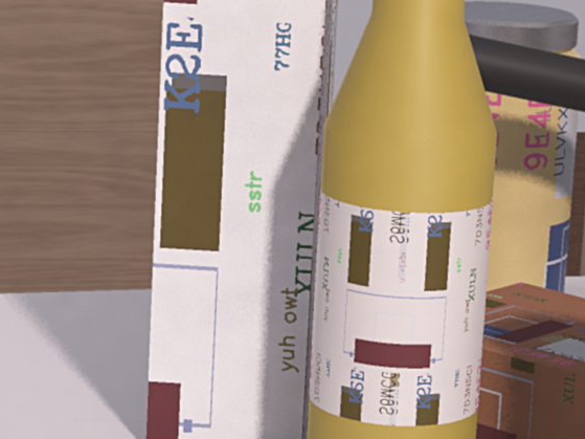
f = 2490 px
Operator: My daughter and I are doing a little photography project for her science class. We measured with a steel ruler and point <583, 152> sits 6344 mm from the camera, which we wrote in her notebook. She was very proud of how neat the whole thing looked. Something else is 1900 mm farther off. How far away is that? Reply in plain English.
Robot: Going by the figure you gave, it's 8244 mm.
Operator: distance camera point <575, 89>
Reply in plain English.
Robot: Depth: 1153 mm.
